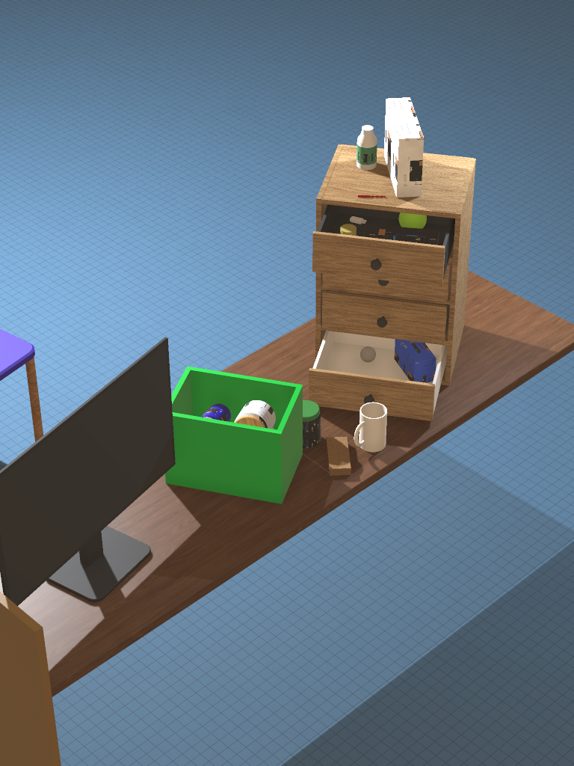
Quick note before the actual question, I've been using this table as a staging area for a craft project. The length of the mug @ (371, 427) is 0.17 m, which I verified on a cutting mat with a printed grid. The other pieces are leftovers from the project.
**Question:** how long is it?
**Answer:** 0.17 m

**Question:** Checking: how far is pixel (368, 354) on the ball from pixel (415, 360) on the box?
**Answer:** Around 0.22 m

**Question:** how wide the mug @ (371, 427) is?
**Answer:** Around 0.1 m

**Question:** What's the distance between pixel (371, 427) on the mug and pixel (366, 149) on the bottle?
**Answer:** Around 0.99 m

